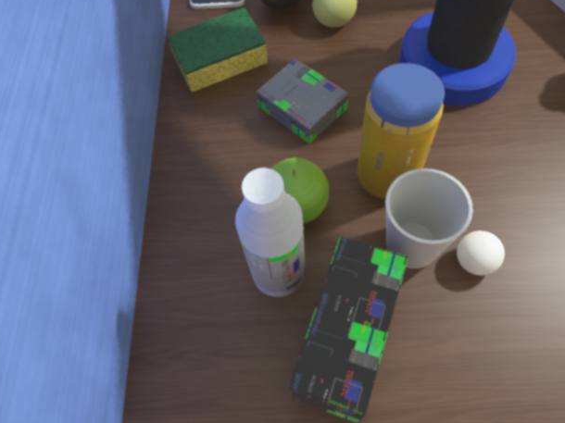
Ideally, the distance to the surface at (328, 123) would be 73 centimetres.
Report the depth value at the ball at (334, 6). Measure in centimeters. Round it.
63 centimetres.
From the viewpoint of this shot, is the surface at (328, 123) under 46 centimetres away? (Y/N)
N.
